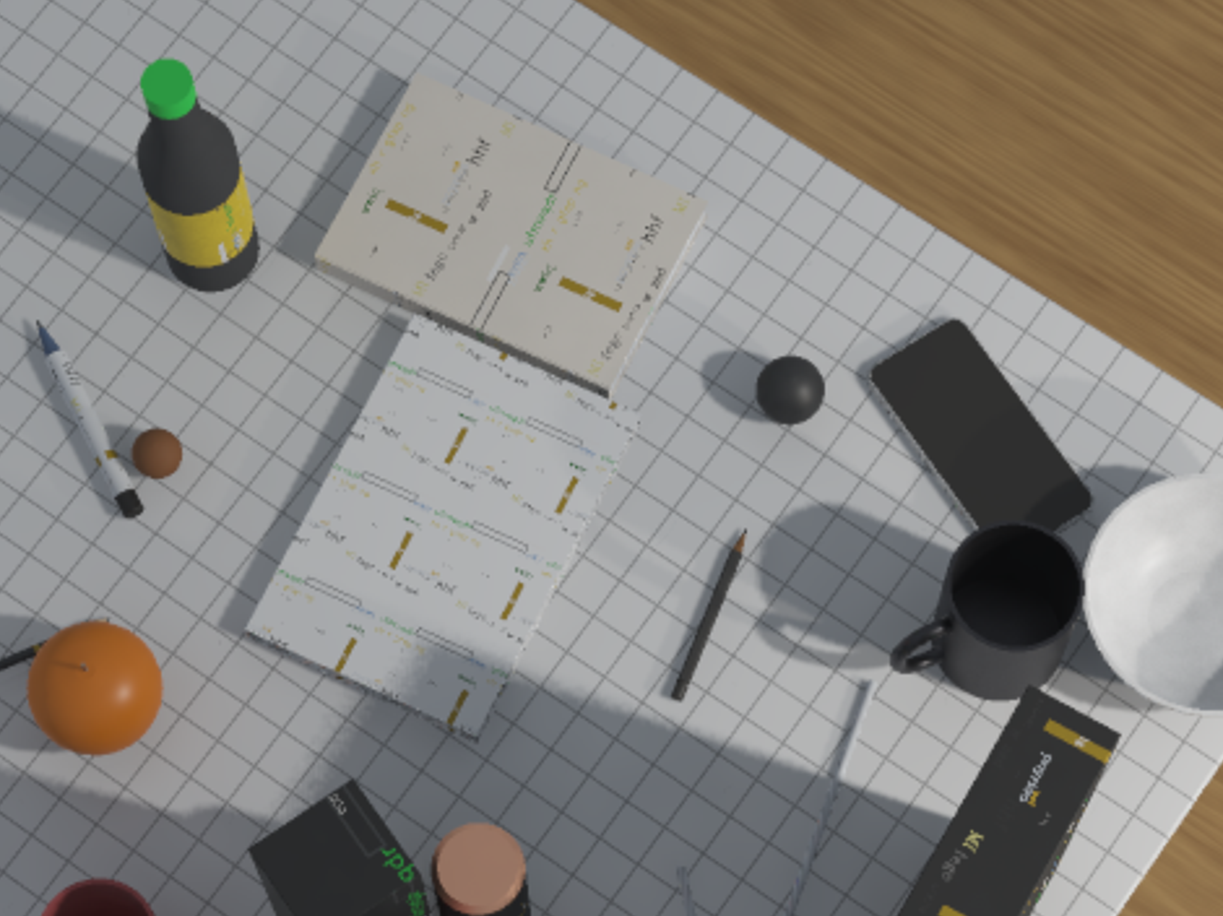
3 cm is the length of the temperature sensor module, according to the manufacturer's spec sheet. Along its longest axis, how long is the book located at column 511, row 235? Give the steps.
Depth ≈ 217.8 cm
Endpoints: (364, 170), (659, 301)
Size in pixels = sqrt((659 - 364)^2 + (301 - 170)^2) = 323 px
Focal length ≈ 3470 px
Actual size = depth * size in pixels / focal length = 217.8 * 323 / 3470 = 20.3 cm
